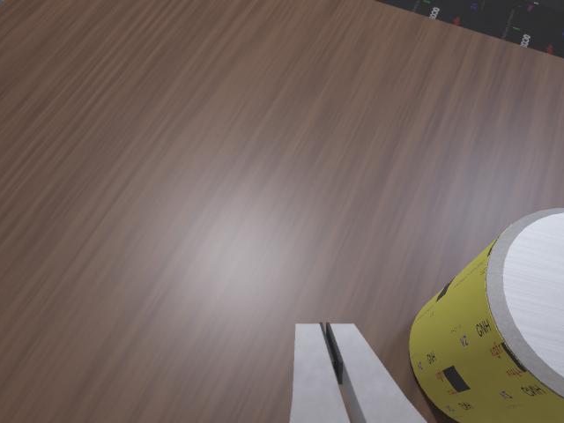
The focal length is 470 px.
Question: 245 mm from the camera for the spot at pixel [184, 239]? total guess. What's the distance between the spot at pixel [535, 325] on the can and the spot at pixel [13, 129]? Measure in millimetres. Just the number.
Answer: 334

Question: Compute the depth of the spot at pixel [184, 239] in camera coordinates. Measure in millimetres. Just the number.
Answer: 289

